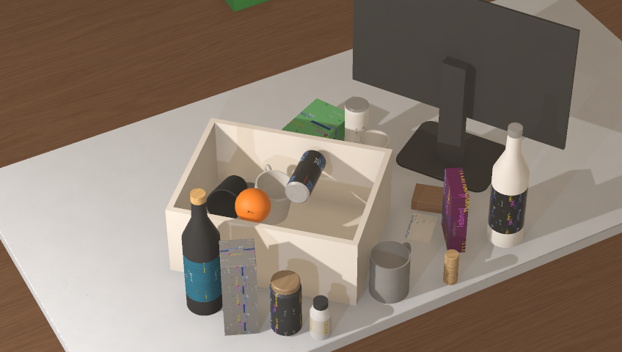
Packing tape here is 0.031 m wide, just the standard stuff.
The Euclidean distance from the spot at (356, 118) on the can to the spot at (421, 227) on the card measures 0.3 m.
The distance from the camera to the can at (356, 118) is 3.7 m.
